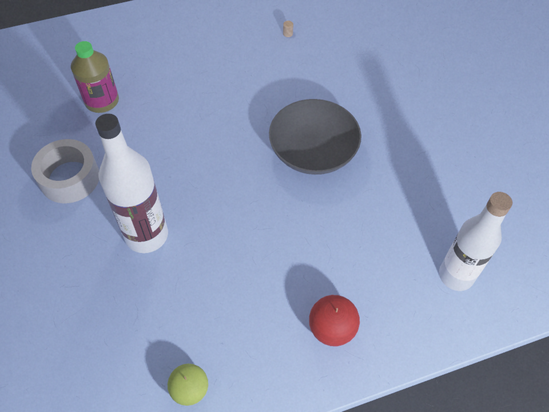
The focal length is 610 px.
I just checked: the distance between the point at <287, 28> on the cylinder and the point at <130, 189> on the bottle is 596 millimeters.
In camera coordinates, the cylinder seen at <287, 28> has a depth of 1297 millimeters.
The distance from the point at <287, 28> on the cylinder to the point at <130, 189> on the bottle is 596 millimeters.
